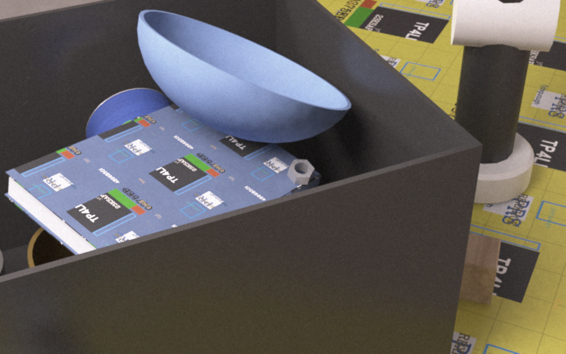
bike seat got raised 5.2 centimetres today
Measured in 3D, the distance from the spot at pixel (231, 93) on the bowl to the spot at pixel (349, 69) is 14.1 centimetres.
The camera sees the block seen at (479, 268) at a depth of 74.5 centimetres.
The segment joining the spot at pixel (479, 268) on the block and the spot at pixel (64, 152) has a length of 34.6 centimetres.
